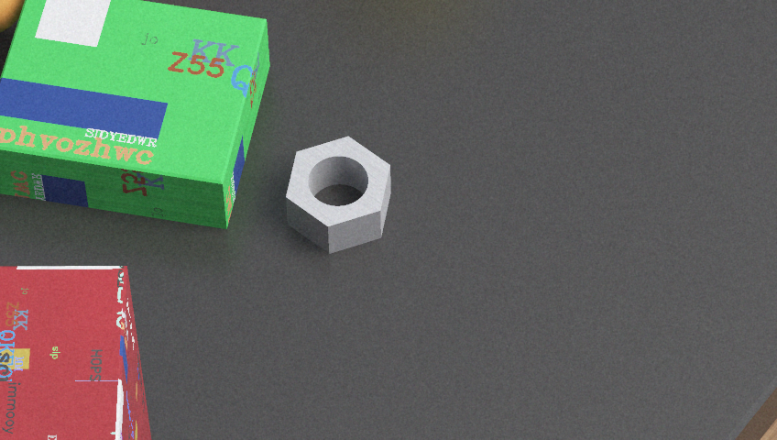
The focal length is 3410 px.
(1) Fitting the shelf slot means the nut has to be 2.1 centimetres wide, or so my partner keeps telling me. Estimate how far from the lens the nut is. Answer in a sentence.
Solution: Along the camera's viewing axis, the nut is 115.1 centimetres out.
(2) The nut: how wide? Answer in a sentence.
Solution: The width of the nut is 3.4 centimetres.
